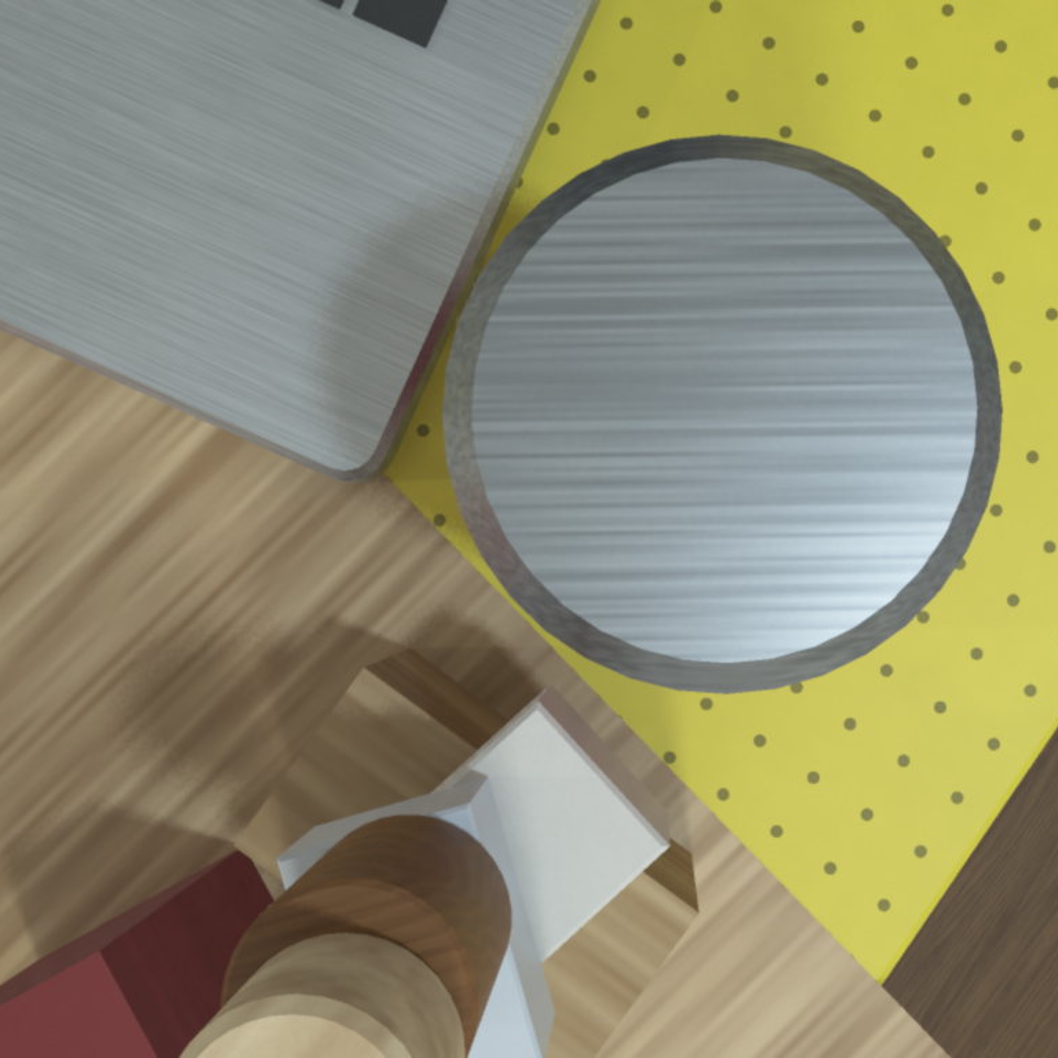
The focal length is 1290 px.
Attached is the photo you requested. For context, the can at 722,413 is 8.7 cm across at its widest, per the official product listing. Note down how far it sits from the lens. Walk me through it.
Real span = 8.7 cm (from the question)
Opposite edges: (525, 216), (920, 611)
Span in pixels = sqrt((920 - 525)**2 + (611 - 216)**2) = 559 px
Distance from the camera = focal length * real span / span in pixels = 1290 * 8.7 / 559 = 20.1 cm
